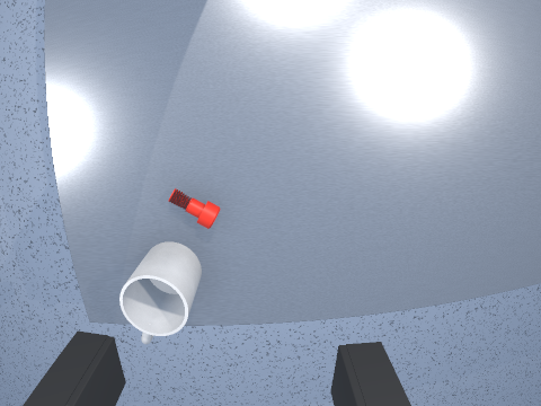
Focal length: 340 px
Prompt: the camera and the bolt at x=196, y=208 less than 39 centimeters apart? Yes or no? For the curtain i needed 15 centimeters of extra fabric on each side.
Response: Yes

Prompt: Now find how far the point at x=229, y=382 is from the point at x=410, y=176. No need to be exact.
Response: Approximately 133 centimeters

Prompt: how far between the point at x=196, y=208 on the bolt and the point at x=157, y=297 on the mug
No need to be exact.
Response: Approximately 11 centimeters

